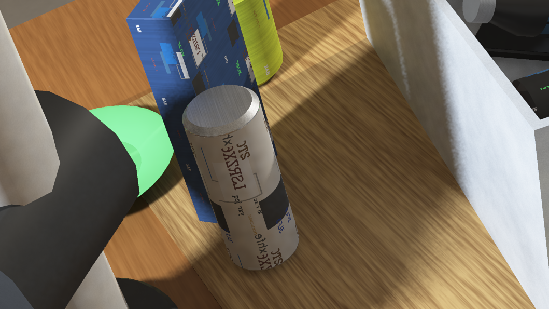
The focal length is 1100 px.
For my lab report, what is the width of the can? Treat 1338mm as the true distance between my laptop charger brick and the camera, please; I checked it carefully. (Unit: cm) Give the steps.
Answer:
Distance ≈ 74.6 cm
Edge pixels: (206, 189), (278, 165)
Size in the image = √((278 − 206)² + (189 − 165)²) = 76 px
True size = distance × size in the image / focal length = 74.6 × 76 / 1100 = 5.2 cm
